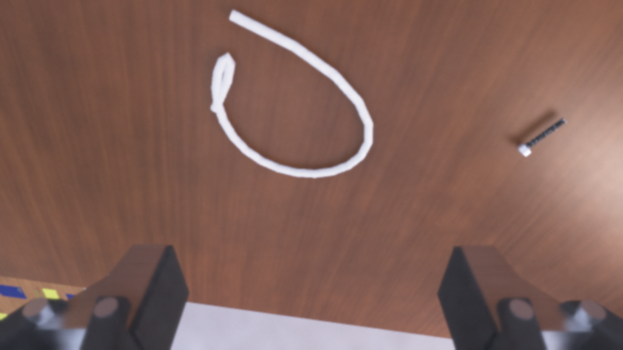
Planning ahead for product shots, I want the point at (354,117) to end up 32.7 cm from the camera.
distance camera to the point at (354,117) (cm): 19.3
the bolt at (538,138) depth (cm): 19.3
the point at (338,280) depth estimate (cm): 29.4
